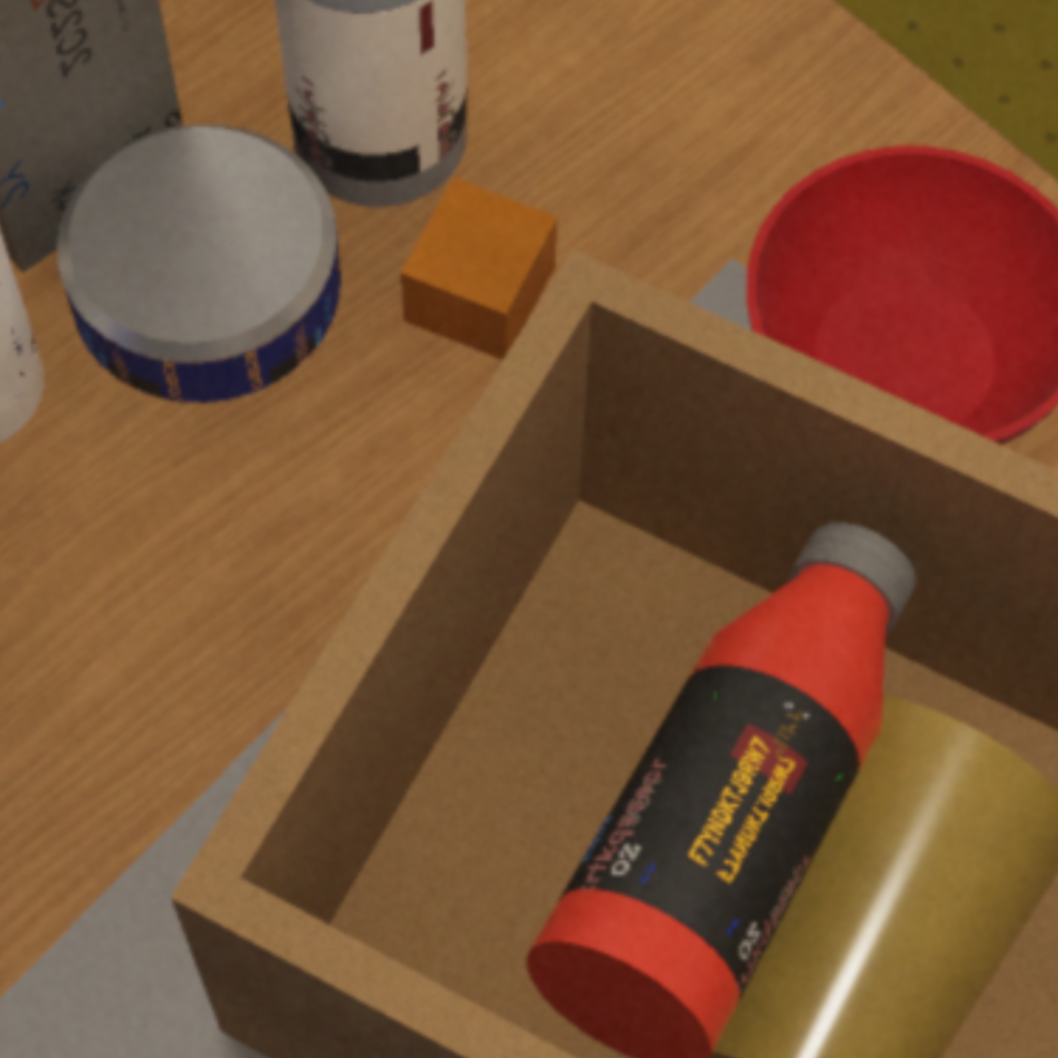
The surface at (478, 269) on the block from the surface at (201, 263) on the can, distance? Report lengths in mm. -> 83
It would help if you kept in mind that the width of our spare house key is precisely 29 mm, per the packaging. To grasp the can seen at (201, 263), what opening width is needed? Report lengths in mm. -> 82
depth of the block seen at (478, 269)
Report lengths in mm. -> 780
